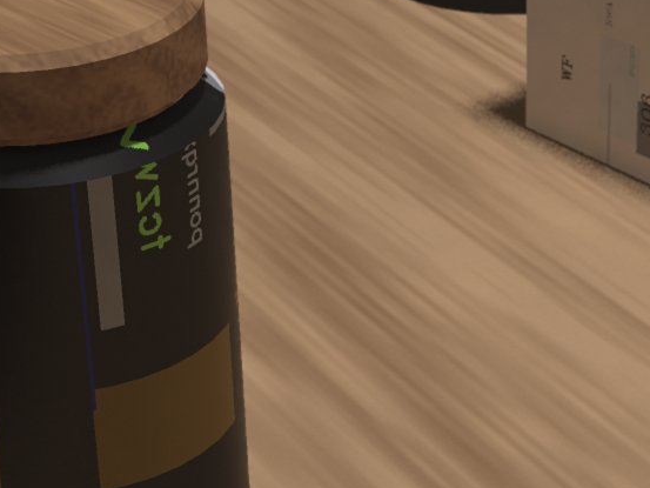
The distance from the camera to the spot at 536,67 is 59 centimetres.
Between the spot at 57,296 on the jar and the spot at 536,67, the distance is 25 centimetres.
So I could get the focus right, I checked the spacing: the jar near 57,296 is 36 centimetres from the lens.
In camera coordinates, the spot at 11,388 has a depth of 36.8 centimetres.
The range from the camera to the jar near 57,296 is 36 centimetres.
